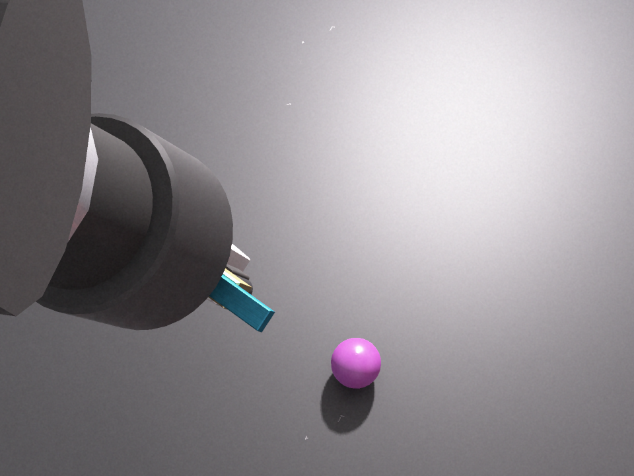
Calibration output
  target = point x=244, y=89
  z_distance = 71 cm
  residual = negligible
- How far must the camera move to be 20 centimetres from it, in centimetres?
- 51 centimetres
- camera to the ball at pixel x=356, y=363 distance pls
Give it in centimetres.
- Approx. 60.4 centimetres
